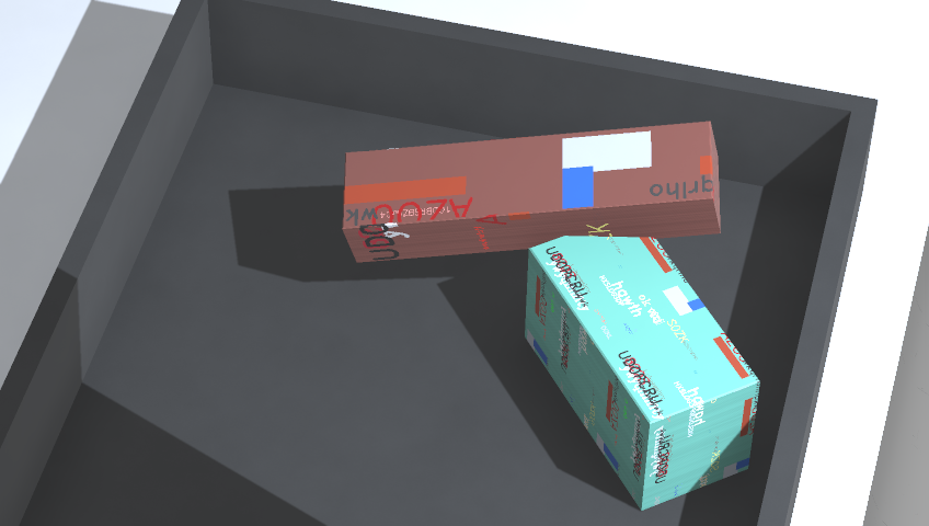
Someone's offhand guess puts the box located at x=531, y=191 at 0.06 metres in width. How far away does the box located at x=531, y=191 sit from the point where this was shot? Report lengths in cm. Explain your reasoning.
Real size ≈ 5.8 cm
Edge pixels: (525, 137), (534, 246)
Size in the image = √((534 − 525)² + (246 − 137)²) = 109 px
Focal length ≈ 2950 px
Distance from the camera = focal length × real size ÷ size in the image = 2950 × 5.8 ÷ 109 = 157.0 cm
